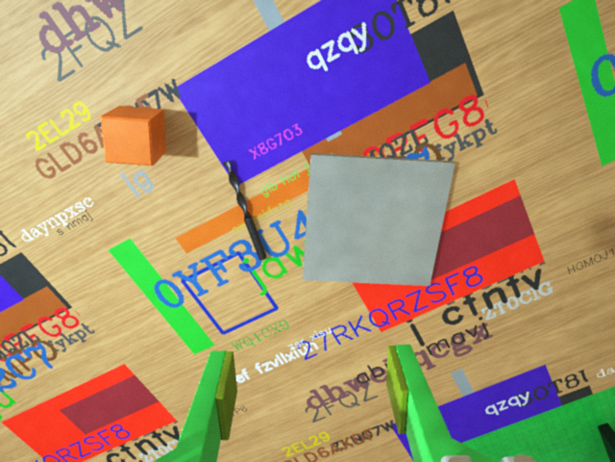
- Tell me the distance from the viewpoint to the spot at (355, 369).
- Relative to the camera, the spot at (355, 369) sits at a depth of 17.3 in.
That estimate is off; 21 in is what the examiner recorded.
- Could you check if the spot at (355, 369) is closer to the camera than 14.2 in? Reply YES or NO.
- NO
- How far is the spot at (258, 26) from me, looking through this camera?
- In camera coordinates, the spot at (258, 26) has a depth of 14.8 in.
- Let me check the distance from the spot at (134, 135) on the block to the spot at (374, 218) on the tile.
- A straight line from the spot at (134, 135) on the block to the spot at (374, 218) on the tile would be 8.8 in long.
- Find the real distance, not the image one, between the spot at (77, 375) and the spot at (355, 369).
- The distance from the spot at (77, 375) to the spot at (355, 369) is 12.4 in.
